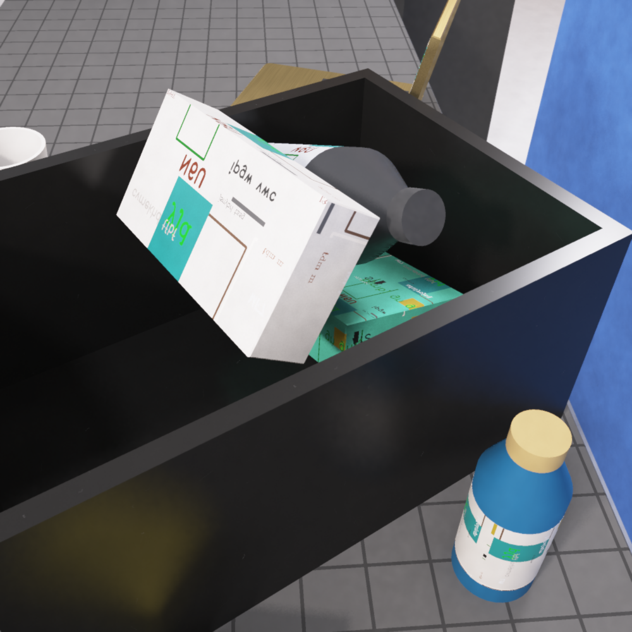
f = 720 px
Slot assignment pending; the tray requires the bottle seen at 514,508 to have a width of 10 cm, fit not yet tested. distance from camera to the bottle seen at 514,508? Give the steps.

Actual size ≈ 4.9 cm
Edge pixels: (469, 491), (561, 519)
Size in pixels = √((561 - 469)² + (519 - 491)²) = 96 px
Distance = focal length · actual size / size in pixels = 720 · 4.9 / 96 = 36.8 cm
